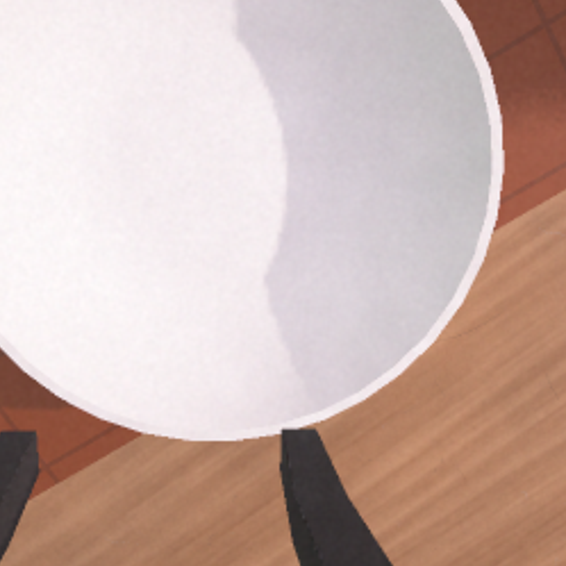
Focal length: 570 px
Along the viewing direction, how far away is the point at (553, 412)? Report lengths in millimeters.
I'd estimate 230 mm.
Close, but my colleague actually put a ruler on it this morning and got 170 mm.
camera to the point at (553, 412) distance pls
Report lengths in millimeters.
The stated value is 170 mm.
